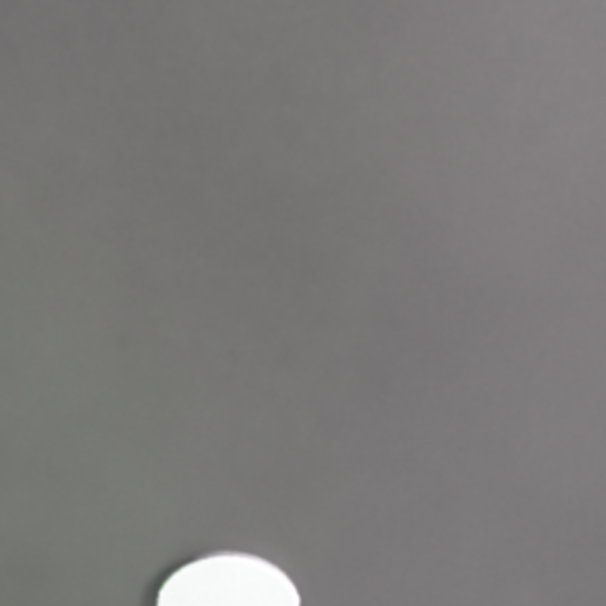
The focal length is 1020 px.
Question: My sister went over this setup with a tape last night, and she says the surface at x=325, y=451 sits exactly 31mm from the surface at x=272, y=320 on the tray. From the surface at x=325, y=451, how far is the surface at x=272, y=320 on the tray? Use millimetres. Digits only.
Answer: 31

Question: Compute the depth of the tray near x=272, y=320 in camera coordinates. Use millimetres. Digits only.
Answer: 186

